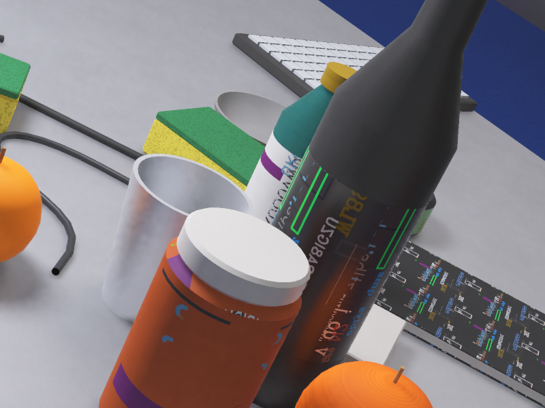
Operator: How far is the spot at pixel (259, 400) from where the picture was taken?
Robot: 720 mm
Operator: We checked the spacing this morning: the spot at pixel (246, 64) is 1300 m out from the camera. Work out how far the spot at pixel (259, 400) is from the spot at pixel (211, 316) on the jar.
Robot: 149 mm
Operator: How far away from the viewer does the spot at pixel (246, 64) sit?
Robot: I think there's been a mix-up: it looks like 1257 mm, not 1300 m.
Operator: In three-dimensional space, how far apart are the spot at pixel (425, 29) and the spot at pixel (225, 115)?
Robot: 444 mm
